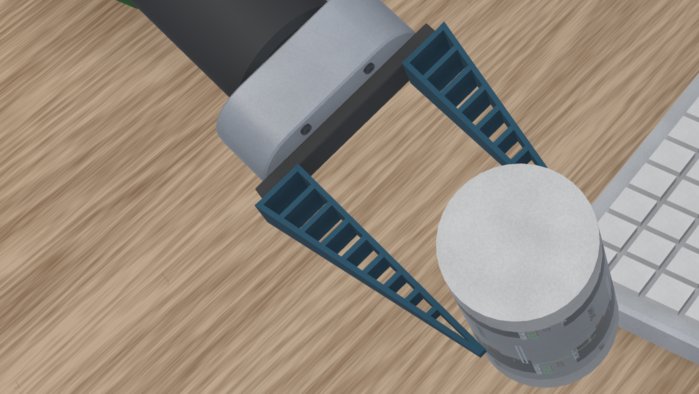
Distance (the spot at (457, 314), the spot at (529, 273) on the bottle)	203 millimeters
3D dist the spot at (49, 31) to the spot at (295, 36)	263 millimeters
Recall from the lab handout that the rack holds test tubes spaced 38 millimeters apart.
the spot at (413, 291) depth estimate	784 millimeters
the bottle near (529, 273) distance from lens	704 millimeters
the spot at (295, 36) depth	805 millimeters
